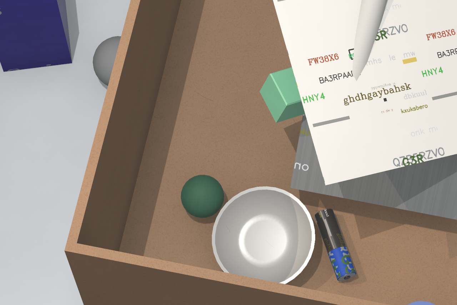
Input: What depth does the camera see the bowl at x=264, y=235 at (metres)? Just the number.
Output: 1.257
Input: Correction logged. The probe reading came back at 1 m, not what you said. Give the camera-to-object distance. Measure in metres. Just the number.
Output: 1
